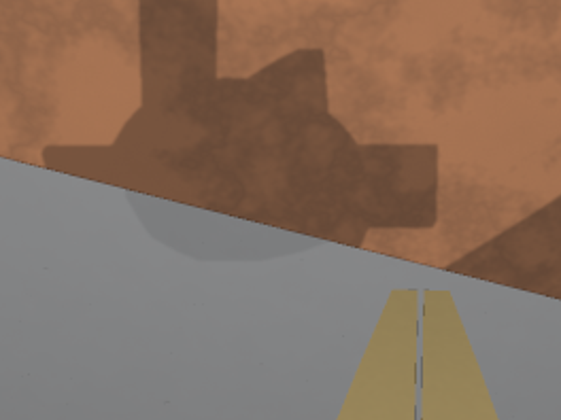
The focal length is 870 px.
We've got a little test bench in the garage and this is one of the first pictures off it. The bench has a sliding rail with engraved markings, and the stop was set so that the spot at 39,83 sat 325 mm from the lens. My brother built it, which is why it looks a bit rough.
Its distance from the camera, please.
325 mm.
